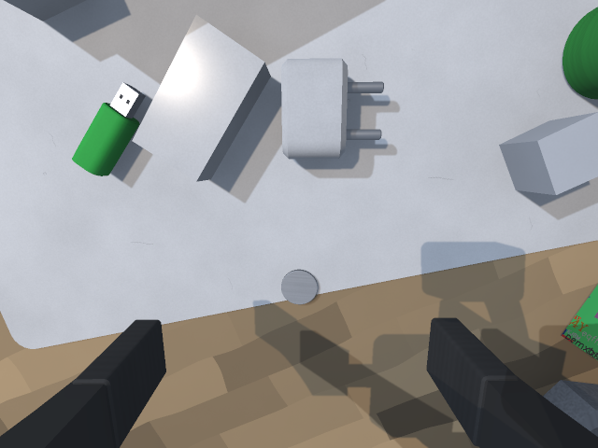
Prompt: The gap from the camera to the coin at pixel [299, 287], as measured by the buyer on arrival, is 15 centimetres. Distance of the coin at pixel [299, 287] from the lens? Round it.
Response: The depth is 15 centimetres.

